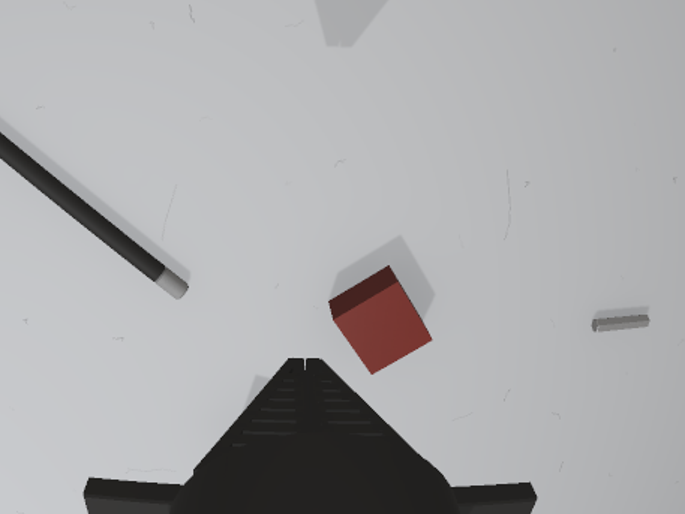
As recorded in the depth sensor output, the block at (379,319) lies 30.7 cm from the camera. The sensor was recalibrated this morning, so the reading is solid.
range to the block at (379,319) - 30.7 cm
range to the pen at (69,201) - 27 cm
